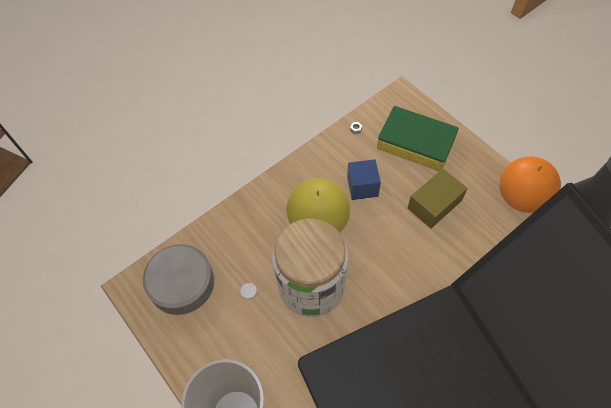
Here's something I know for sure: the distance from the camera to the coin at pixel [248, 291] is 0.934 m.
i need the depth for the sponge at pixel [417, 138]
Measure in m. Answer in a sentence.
The camera is 1.037 m from the sponge at pixel [417, 138].
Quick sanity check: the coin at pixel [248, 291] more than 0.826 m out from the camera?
yes
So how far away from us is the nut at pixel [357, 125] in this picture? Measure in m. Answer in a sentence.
The depth is 1.101 m.
